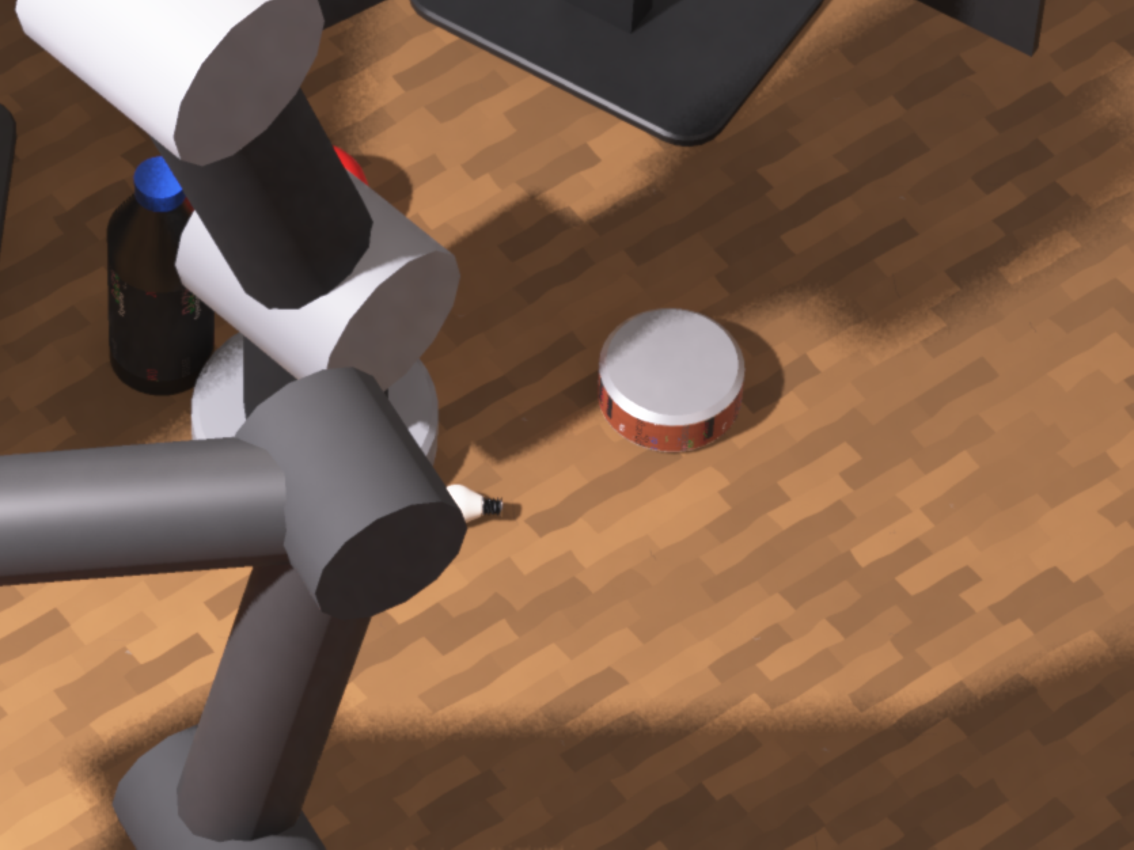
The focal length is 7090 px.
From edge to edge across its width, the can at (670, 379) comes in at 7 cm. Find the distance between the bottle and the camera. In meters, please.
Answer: Depth: 3.38 meters.
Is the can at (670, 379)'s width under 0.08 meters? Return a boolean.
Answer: true
